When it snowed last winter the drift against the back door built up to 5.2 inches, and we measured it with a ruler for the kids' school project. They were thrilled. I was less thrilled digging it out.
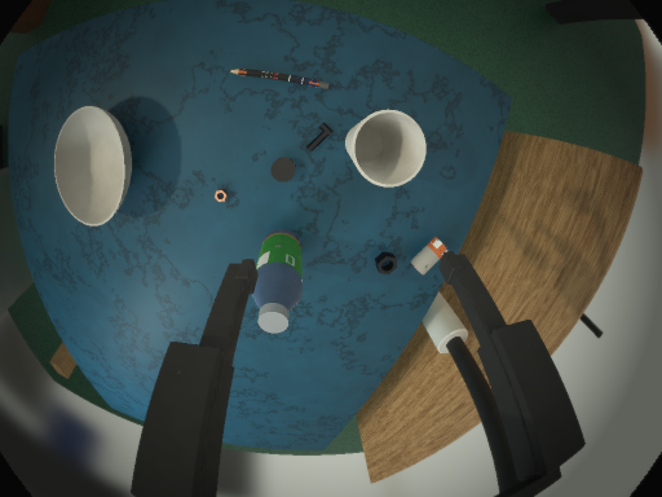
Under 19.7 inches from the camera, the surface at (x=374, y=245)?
yes
